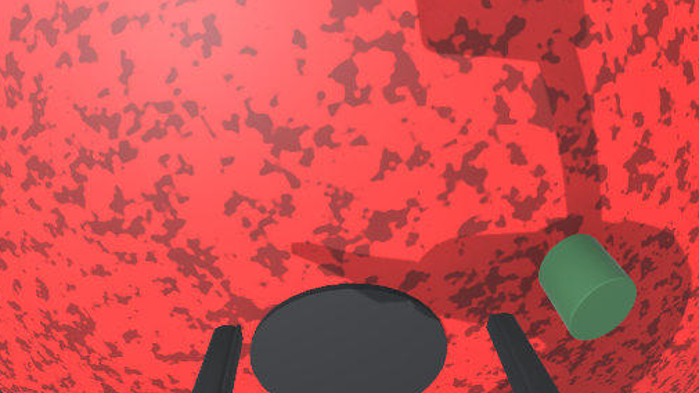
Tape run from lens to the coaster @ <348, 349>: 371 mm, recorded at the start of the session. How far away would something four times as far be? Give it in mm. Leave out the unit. 1484
